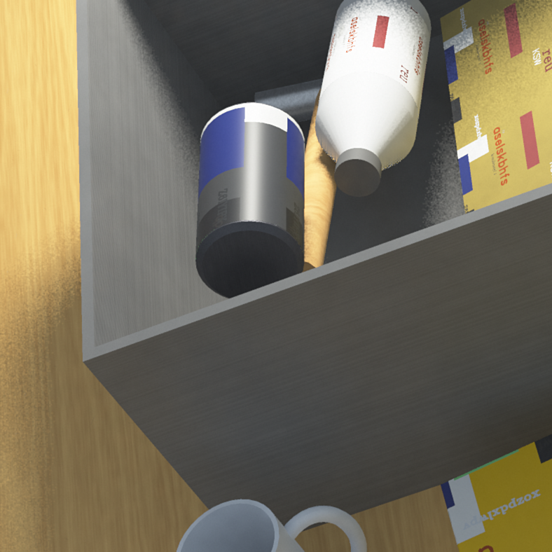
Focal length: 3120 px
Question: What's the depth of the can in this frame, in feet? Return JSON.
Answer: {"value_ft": 6.2}

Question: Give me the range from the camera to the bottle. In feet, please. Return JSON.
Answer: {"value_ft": 6.7}

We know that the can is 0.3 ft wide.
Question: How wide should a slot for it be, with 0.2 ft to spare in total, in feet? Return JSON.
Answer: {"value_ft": 0.5}

